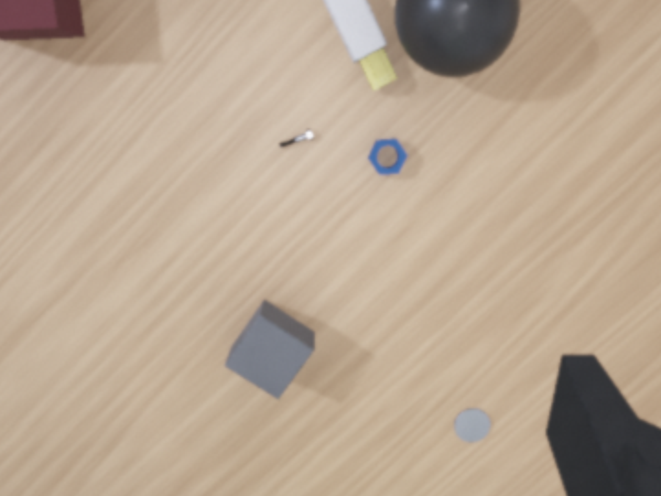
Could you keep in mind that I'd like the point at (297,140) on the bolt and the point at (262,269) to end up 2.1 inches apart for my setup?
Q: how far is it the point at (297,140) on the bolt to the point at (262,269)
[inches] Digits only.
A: 2.6
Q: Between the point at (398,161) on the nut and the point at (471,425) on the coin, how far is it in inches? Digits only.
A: 5.7
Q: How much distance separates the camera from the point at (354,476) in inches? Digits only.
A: 14.7
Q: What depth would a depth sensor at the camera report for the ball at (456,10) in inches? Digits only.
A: 11.1
